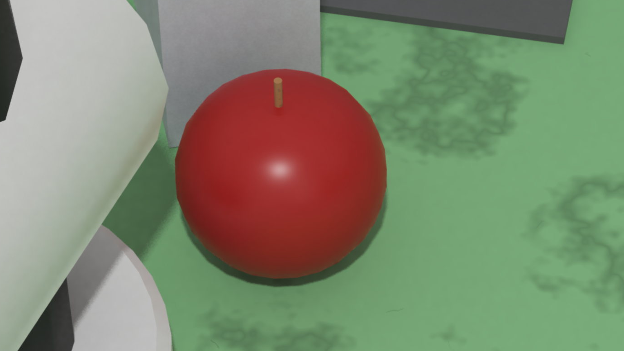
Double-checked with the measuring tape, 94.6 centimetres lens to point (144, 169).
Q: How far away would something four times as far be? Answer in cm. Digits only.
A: 378.4
